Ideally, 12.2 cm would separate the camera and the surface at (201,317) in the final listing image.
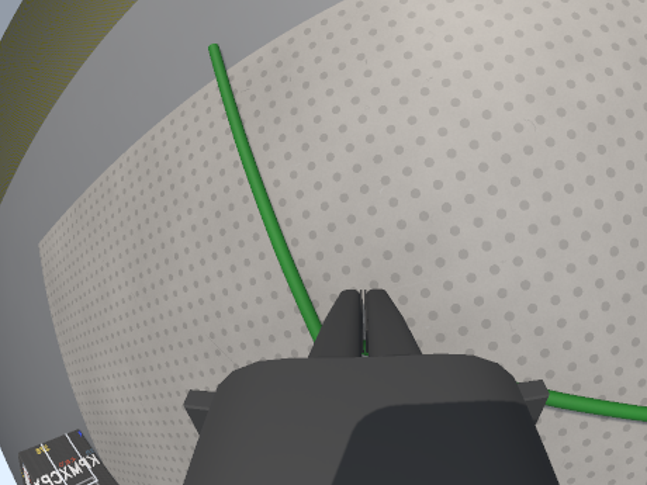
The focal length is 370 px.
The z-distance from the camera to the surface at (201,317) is 16.4 cm.
